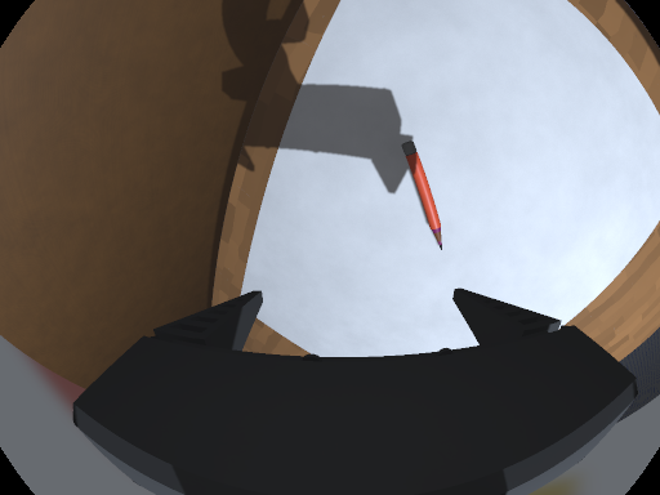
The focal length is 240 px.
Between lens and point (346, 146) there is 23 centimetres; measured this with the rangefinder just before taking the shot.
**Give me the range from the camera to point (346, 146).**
The camera is 23 centimetres from point (346, 146).

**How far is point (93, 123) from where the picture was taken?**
That's 28.7 centimetres.

